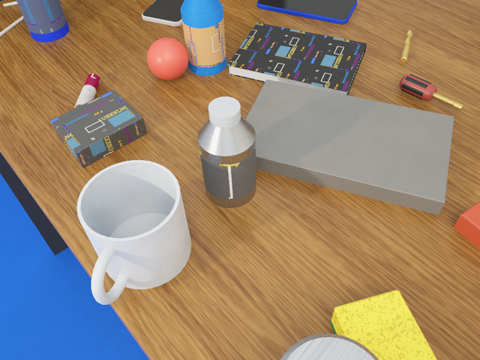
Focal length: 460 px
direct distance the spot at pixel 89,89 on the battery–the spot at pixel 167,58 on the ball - 115 millimeters
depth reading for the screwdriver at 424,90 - 589 millimeters
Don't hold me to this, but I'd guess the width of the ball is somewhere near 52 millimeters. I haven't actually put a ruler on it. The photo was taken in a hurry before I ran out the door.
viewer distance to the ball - 609 millimeters
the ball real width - 55 millimeters
